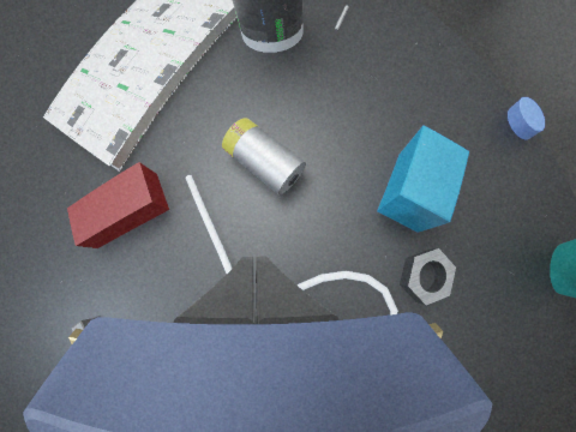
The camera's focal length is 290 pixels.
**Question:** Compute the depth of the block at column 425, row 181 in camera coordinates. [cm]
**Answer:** About 17.3 centimeters

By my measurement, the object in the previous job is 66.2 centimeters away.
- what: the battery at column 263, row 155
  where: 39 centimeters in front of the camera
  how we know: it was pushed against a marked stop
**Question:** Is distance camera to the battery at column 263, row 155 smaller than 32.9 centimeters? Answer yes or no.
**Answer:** No

